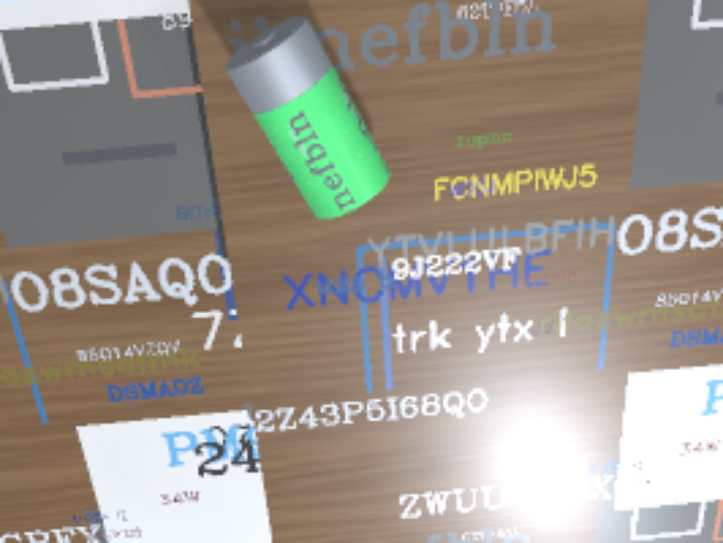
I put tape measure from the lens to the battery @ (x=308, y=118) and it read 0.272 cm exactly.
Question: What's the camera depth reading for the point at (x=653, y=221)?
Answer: 0.323 meters

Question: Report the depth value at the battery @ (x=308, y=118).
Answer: 0.272 cm can't be right. It looks like about 0.272 meters.

